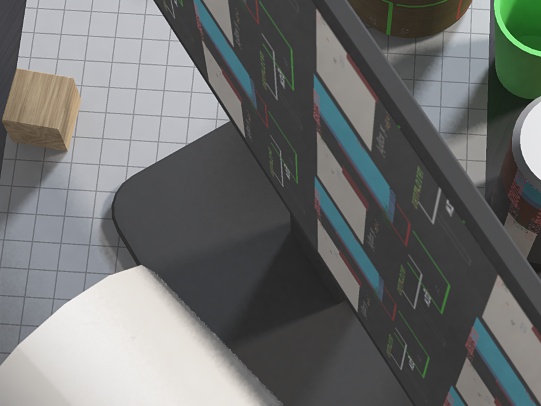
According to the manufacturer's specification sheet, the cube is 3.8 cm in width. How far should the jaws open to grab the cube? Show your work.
Real span ≈ 3.8 cm (your figure)
There's nothing to calculate: the width is 3.8 cm.
